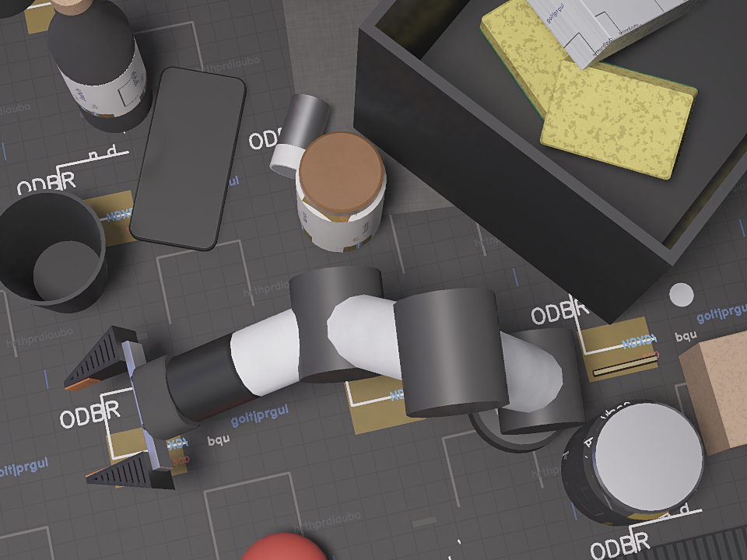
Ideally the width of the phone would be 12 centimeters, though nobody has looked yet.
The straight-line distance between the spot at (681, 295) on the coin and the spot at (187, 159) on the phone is 41 centimeters.
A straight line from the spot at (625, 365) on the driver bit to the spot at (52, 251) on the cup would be 46 centimeters long.
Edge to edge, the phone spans 7 centimeters.
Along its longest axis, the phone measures 15 centimeters.
